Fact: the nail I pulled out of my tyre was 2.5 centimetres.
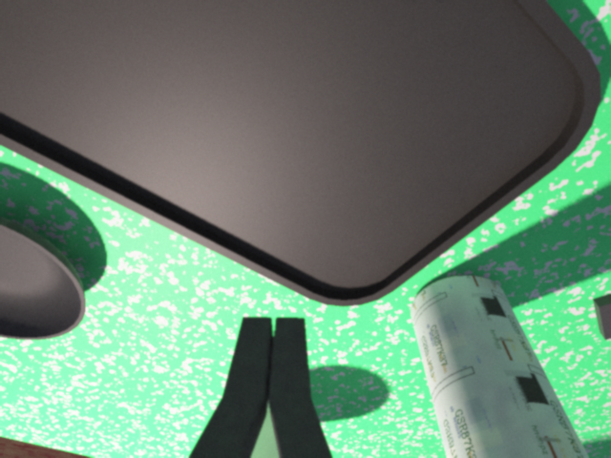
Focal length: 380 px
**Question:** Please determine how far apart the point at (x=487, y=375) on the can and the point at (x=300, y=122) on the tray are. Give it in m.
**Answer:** 0.166 m

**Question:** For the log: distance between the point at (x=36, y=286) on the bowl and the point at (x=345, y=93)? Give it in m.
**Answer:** 0.25 m

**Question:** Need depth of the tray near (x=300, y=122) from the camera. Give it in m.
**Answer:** 0.193 m

